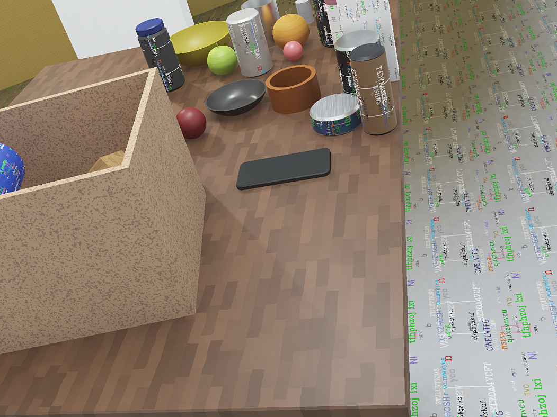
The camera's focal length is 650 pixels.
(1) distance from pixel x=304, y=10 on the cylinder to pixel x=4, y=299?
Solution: 96.2 centimetres
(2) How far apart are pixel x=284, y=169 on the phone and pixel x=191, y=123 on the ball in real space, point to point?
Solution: 22.7 centimetres
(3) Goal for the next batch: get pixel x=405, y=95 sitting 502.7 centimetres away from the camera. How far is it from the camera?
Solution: 275.5 centimetres
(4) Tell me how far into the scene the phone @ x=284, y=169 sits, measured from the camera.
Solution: 98.7 centimetres
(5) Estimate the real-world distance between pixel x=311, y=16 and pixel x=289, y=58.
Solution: 20.9 centimetres
